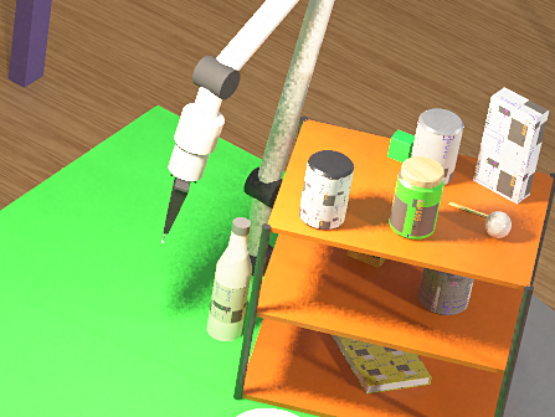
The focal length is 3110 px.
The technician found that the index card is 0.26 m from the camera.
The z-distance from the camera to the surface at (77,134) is 6.75 m.
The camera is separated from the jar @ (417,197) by 4.91 m.
